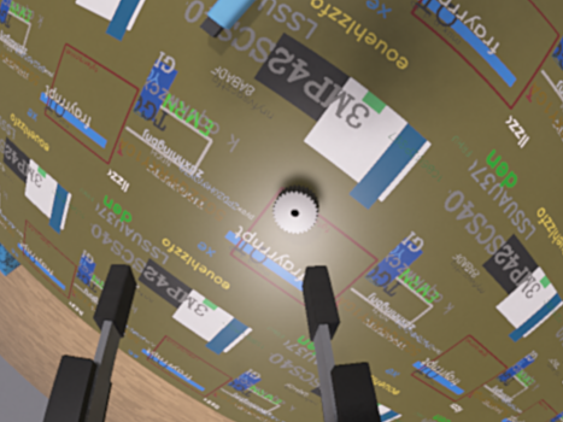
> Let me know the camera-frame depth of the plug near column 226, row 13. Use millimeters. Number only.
183
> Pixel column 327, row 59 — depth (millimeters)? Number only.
202
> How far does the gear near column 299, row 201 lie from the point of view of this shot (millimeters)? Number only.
232
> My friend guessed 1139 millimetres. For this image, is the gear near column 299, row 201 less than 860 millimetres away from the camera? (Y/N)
Y
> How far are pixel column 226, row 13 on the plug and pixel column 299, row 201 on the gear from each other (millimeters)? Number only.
143
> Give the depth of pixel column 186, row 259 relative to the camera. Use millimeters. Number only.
294
